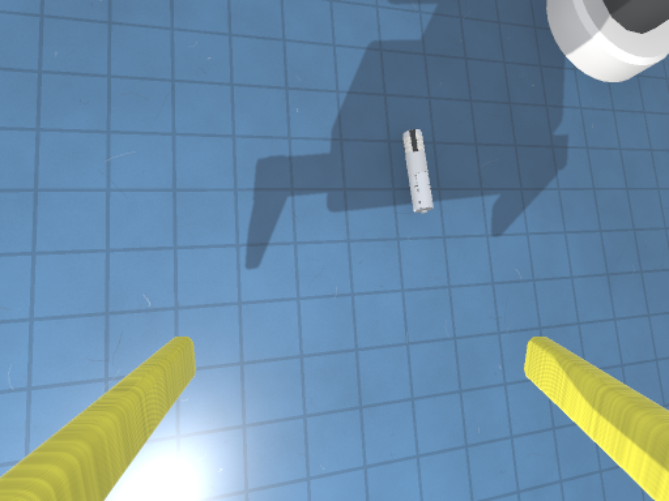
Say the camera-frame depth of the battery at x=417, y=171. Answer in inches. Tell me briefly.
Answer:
Looks like 6.4 inches.
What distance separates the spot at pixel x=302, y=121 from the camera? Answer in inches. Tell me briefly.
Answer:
That's 6.4 inches.
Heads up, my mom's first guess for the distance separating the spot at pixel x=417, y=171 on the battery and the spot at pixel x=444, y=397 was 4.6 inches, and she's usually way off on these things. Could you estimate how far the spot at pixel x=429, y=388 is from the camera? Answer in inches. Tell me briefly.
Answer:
Approximately 6.3 inches.
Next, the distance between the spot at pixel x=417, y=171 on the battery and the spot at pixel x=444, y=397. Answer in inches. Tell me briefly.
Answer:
About 4.8 inches.
